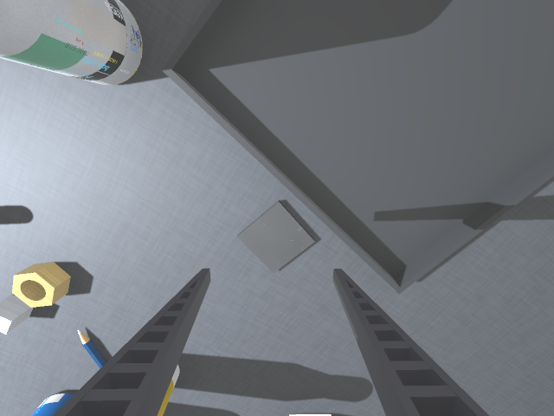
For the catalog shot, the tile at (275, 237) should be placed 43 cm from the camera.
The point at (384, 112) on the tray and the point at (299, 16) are 8.4 cm apart.
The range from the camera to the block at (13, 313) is 21.2 cm.
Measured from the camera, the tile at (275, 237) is 20 cm away.
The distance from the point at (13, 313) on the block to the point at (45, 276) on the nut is 5.4 cm.
